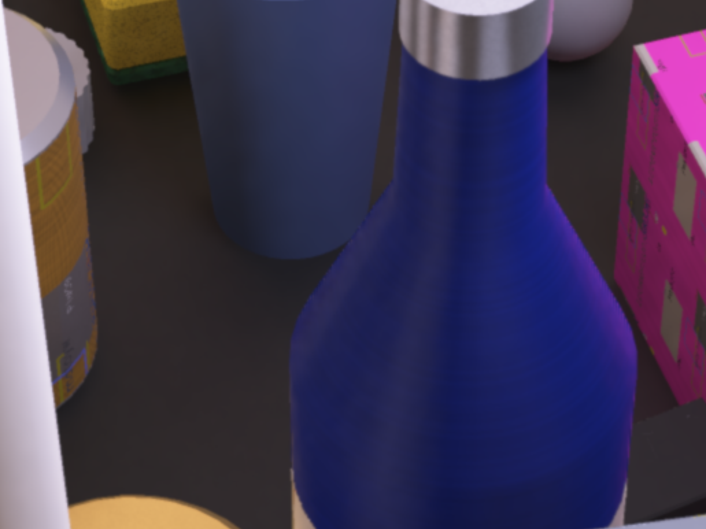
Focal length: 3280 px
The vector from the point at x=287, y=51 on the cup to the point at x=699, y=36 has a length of 115 millimeters.
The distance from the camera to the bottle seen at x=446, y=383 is 681 millimeters.
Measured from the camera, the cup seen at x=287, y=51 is 916 millimeters away.
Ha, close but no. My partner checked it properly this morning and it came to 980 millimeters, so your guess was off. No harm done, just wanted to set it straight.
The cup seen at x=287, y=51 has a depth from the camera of 980 millimeters.
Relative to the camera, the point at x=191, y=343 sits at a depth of 1035 millimeters.
